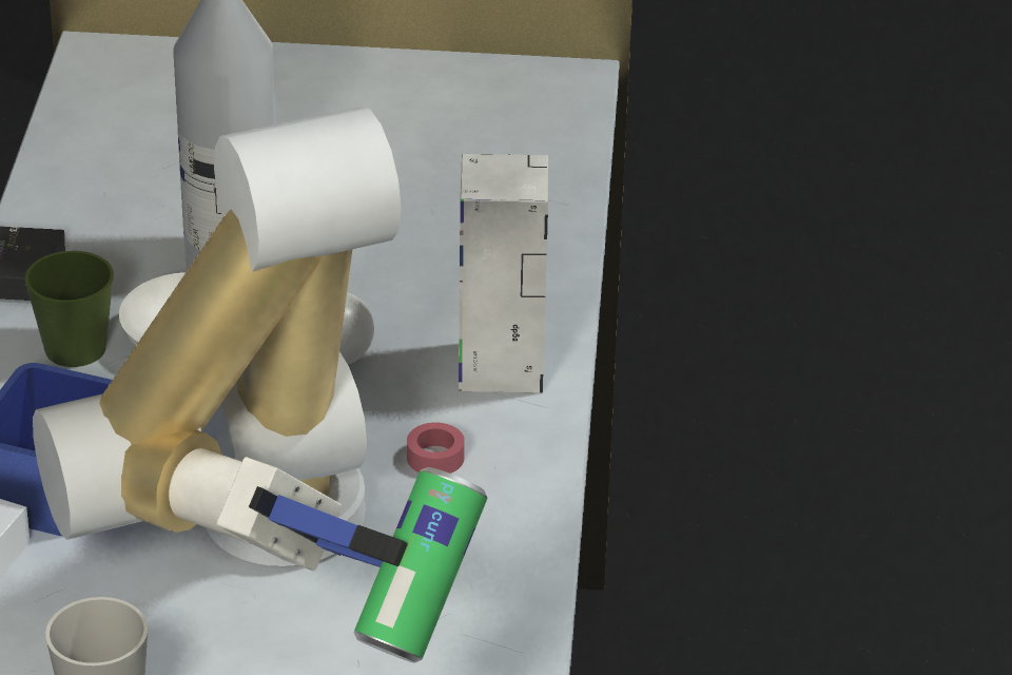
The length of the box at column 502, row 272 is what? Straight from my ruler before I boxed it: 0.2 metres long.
0.2 metres.
